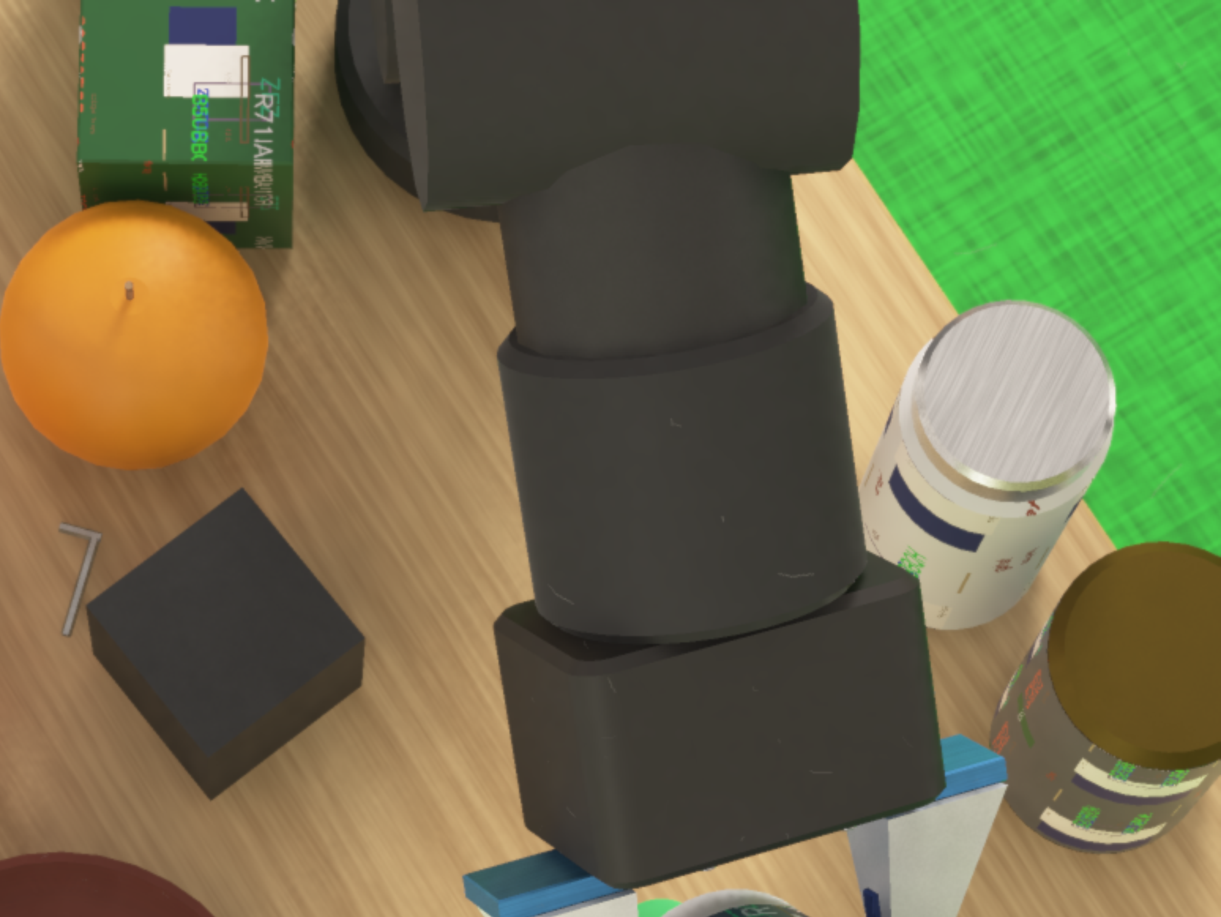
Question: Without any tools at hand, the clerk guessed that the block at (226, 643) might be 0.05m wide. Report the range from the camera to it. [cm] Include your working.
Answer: Real size ≈ 6.8 cm
Endpoints: (139, 709), (313, 576)
Apparent size = √((313 − 139)² + (709 − 576)²) = 219 px
Focal length ≈ 4810 px
Depth = focal length × real size ÷ apparent size = 4810 × 6.8 ÷ 219 = 149.4 cm
